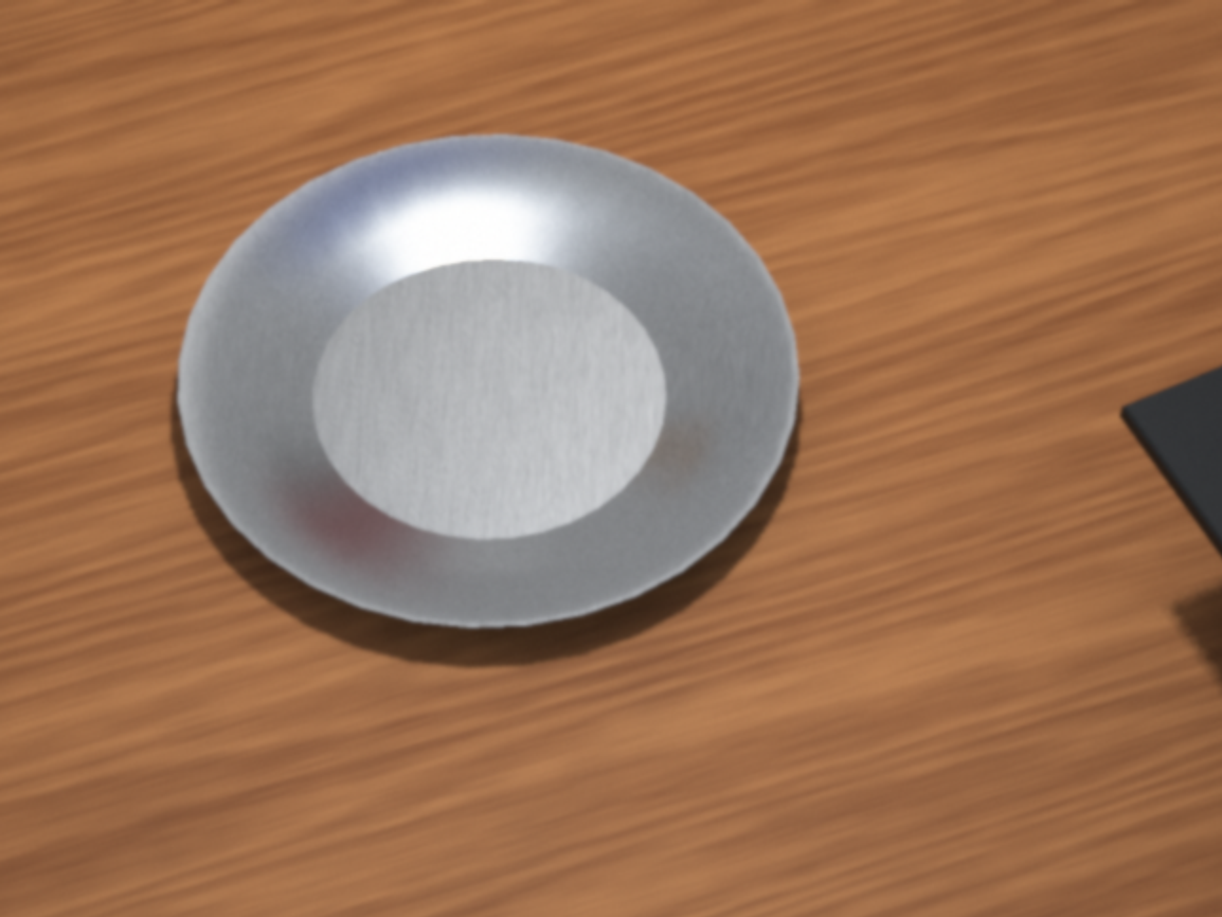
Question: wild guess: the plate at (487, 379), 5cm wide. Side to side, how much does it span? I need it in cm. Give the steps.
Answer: Distance from the camera ≈ 132.0 cm
Edges: (179, 380), (798, 380)
Size in the image = 798 − 179 = 619 px
Focal length ≈ 3320 px
Physical size = distance from the camera × size in the image ÷ focal length = 132.0 × 619 ÷ 3320 = 24.6 cm
